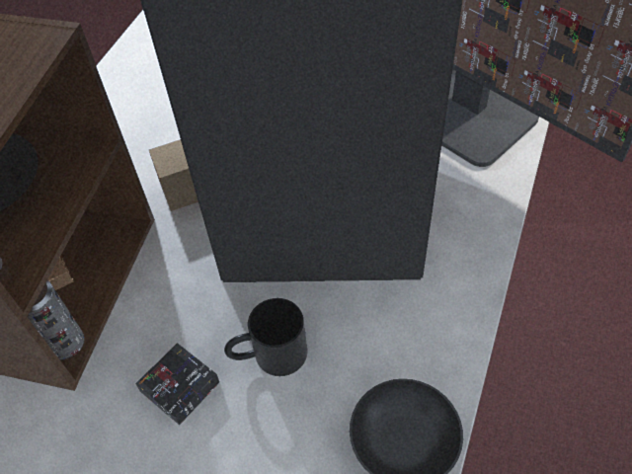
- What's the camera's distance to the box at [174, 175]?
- 1.041 m from the camera.
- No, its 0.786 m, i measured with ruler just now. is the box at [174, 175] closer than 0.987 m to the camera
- Yes.
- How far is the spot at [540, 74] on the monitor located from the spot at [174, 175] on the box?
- I get 0.424 m.
